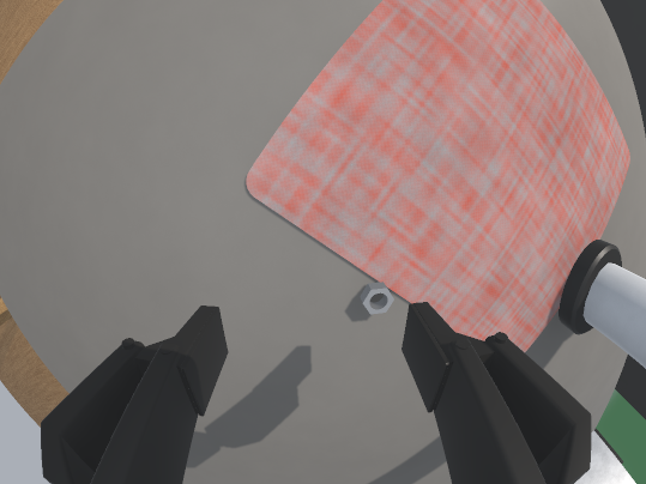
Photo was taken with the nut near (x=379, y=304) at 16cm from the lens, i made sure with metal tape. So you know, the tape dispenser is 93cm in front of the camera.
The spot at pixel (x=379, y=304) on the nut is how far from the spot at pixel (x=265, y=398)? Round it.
12cm.
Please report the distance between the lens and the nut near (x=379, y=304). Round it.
16cm.
